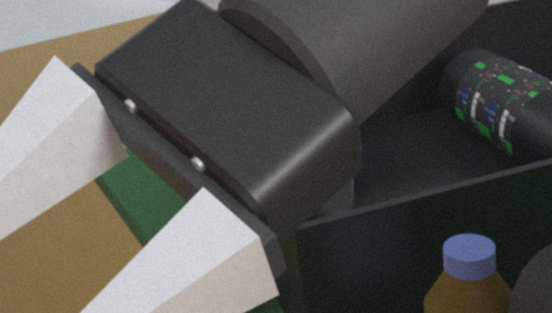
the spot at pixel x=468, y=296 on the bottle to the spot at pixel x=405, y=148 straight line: 44.9 cm.
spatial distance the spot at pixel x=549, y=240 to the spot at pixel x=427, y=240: 10.5 cm.
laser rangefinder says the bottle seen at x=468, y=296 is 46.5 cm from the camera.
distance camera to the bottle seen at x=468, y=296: 46.5 cm.
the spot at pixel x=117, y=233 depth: 254.9 cm.
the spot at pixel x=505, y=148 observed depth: 80.8 cm.
